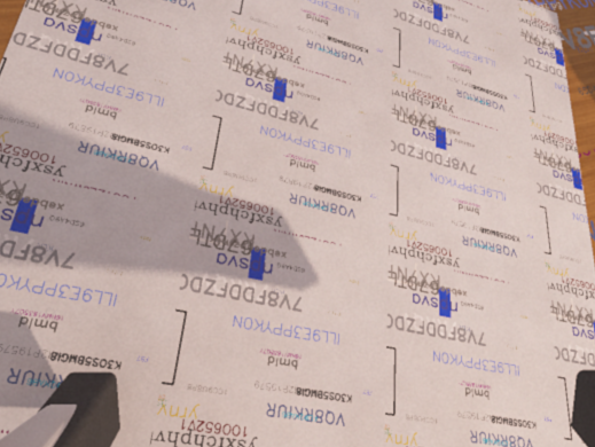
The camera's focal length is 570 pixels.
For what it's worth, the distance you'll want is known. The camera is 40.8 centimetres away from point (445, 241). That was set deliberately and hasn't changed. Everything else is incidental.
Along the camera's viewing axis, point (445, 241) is 40.8 centimetres out.
